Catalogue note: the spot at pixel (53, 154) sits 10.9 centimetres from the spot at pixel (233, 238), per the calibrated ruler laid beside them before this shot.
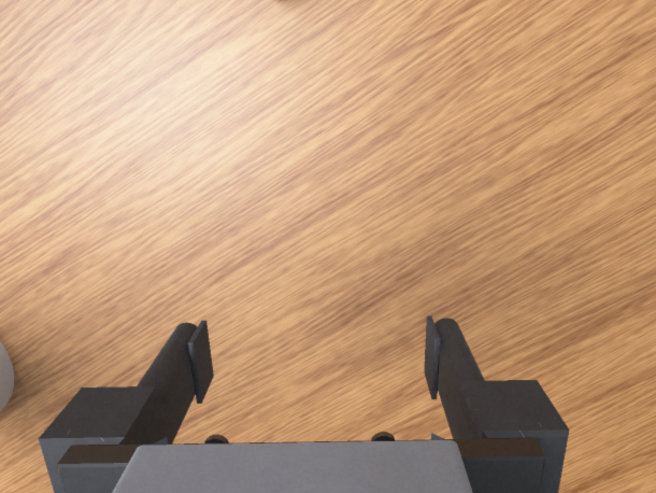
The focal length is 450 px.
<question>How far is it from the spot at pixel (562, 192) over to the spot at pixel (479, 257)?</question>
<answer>~6 centimetres</answer>
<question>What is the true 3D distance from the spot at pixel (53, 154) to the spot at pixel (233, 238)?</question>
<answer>10.9 centimetres</answer>
